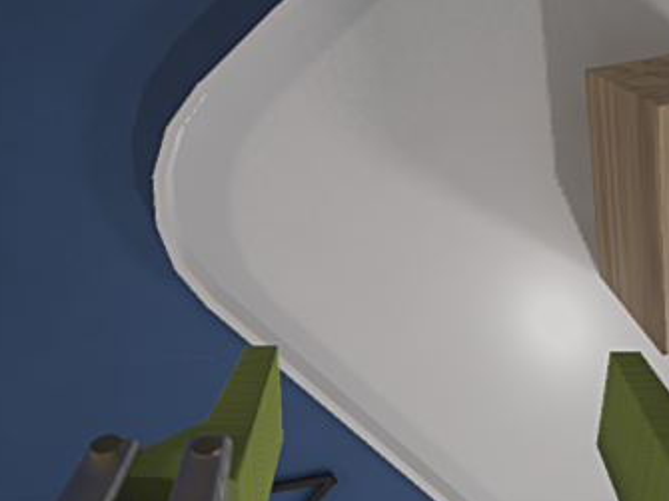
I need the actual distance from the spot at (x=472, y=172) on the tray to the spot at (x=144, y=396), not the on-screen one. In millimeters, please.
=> 160 mm.
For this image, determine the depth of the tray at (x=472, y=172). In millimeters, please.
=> 262 mm.
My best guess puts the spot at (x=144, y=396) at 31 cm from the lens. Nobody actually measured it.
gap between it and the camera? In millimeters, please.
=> 303 mm.
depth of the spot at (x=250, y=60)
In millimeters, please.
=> 247 mm.
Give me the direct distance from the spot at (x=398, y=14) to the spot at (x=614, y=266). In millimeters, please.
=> 119 mm.
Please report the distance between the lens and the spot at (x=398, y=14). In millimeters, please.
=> 240 mm.
